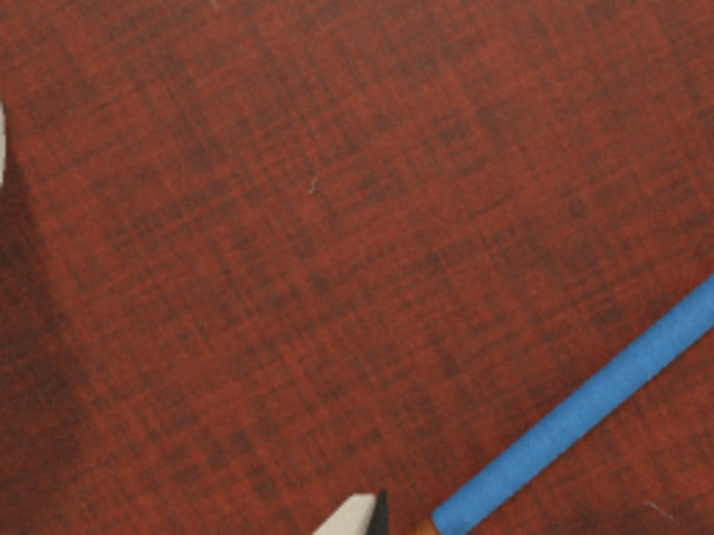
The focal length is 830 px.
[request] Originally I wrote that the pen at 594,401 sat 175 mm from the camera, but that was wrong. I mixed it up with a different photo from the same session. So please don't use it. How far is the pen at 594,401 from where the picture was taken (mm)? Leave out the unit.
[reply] 166
